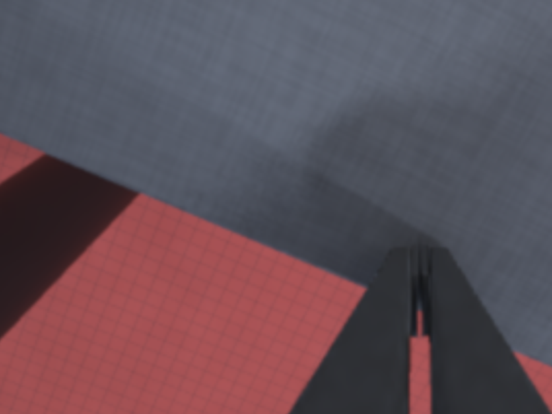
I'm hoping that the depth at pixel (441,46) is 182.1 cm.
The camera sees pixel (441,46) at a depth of 13.7 cm.
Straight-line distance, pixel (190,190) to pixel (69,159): 2.7 cm.
